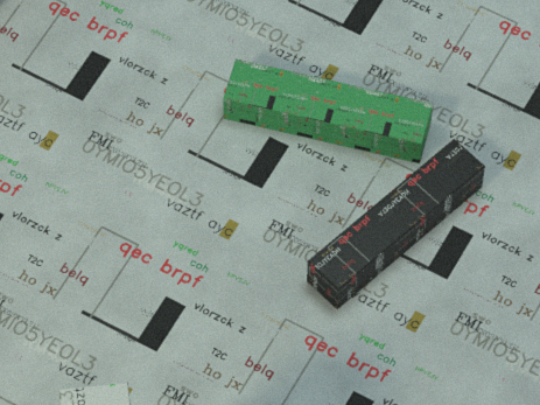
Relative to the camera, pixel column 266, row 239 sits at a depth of 2.73m.
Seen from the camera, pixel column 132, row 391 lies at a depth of 2.65m.
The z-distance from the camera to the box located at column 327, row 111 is 2.76m.
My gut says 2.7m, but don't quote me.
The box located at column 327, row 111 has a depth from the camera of 2.76m.
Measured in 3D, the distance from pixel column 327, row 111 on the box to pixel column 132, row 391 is 0.33m.
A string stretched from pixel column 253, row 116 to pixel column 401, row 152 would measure 0.14m.
